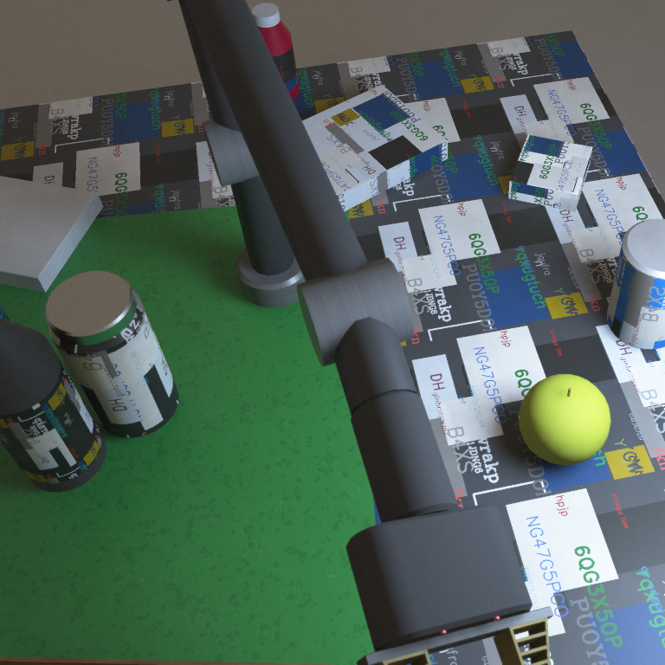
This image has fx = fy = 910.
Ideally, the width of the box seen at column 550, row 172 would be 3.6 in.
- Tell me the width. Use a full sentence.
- The span of the box seen at column 550, row 172 from edge to edge is 3.1 in.
